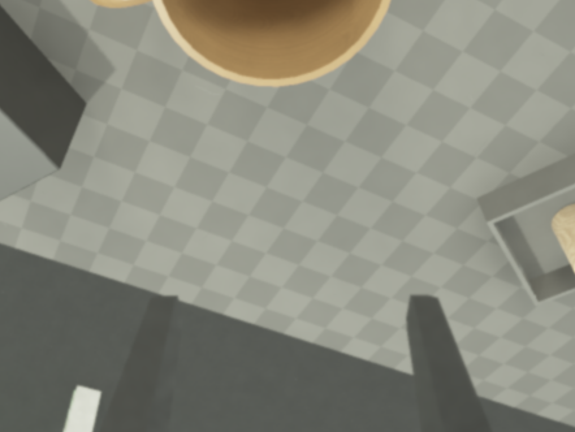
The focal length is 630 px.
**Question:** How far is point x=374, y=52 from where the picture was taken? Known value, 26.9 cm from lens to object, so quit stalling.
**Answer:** 26.9 cm

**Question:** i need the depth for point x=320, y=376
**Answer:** 159.1 cm

